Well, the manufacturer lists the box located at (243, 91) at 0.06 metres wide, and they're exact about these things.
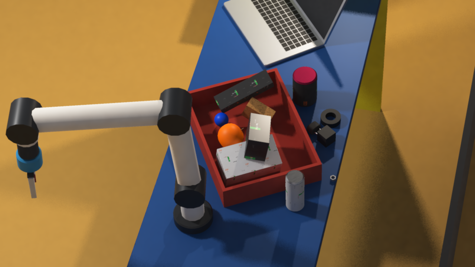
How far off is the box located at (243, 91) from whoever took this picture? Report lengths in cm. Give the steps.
True size ≈ 6.0 cm, as given
Opposite edges: (239, 83), (248, 99)
Apparent size = √((248 − 239)² + (99 − 83)²) = 18 px
Focal length ≈ 1440 px
Distance = focal length × true size / apparent size = 1440 × 6.0 / 18 = 480.0 cm
